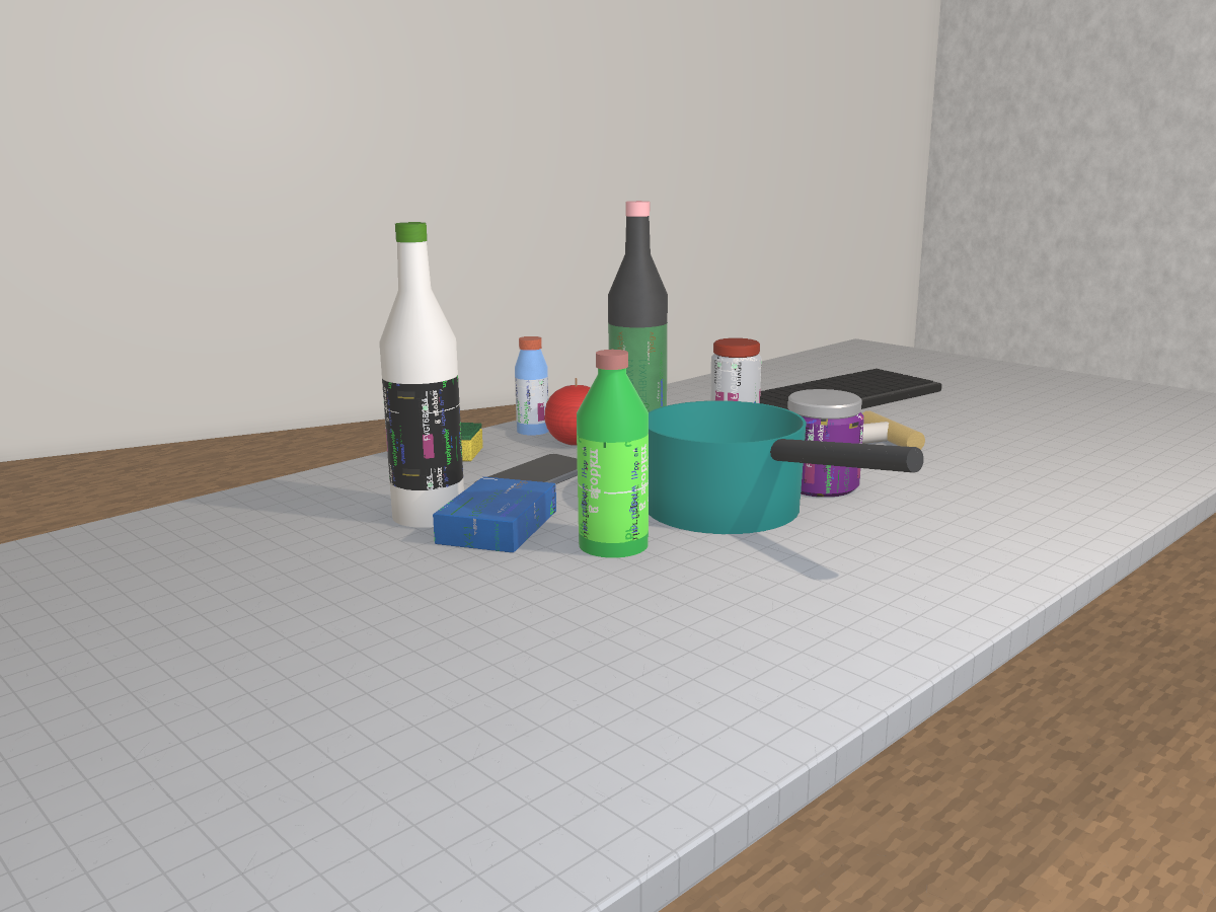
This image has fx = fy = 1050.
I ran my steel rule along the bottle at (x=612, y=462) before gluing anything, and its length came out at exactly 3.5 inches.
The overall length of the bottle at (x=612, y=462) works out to 3.5 inches.
